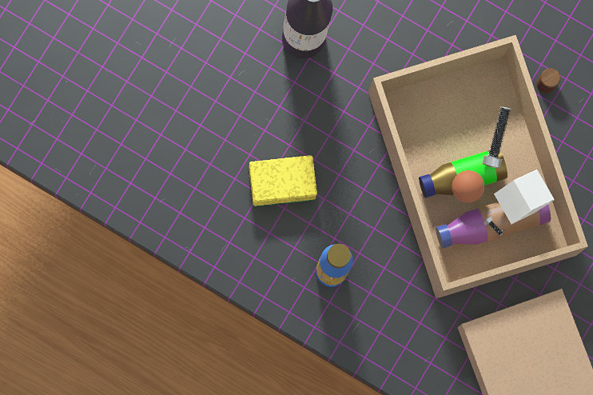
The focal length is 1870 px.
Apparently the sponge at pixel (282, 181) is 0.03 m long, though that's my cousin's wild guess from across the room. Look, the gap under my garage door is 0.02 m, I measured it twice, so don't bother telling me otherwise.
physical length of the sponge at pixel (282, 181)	0.09 m.
